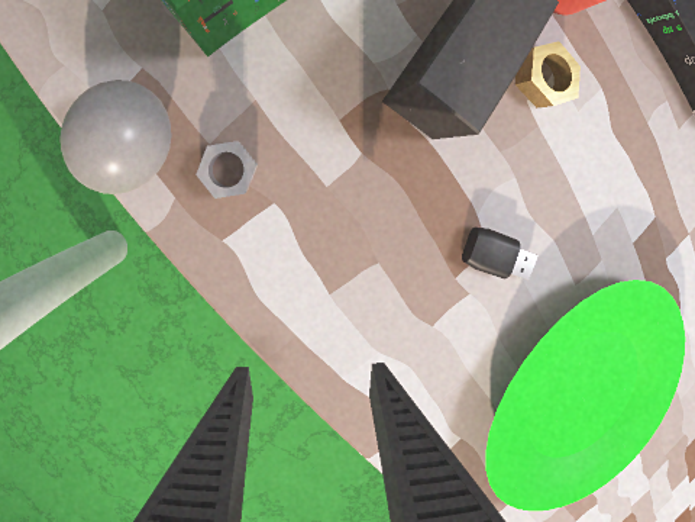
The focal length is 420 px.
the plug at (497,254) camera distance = 0.17 m
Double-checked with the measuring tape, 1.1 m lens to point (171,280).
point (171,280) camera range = 1.1 m
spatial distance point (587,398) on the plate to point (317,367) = 0.17 m
